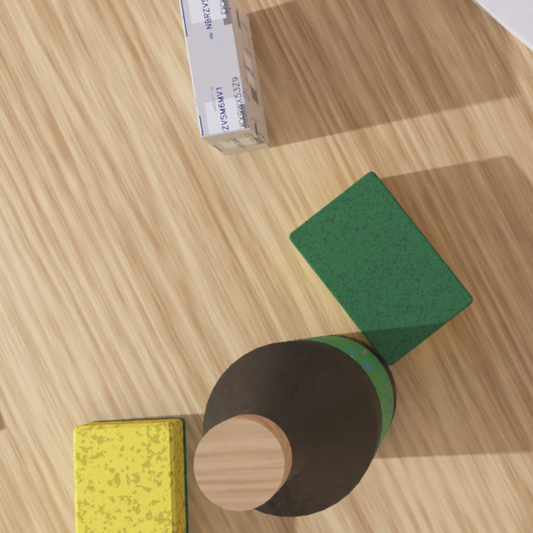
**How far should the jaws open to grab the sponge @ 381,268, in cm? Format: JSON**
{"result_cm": 6.2}

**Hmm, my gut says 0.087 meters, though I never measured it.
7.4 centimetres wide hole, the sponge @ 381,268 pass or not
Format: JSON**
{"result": true}

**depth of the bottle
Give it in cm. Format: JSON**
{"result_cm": 39.4}

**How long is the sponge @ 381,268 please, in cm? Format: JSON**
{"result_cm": 9.6}

